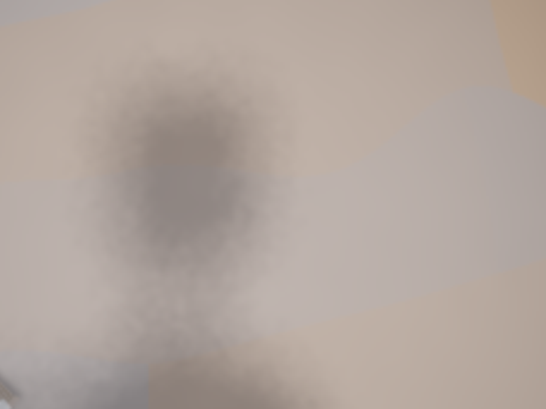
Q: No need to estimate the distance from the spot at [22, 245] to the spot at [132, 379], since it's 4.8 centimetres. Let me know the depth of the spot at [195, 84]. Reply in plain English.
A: The camera is separated from the spot at [195, 84] by 12.8 centimetres.
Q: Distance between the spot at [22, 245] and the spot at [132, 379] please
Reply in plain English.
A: A straight line from the spot at [22, 245] to the spot at [132, 379] would be 4.8 centimetres long.
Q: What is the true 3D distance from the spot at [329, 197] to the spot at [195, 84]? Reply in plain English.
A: The direct distance between the spot at [329, 197] and the spot at [195, 84] works out to 4.6 centimetres.
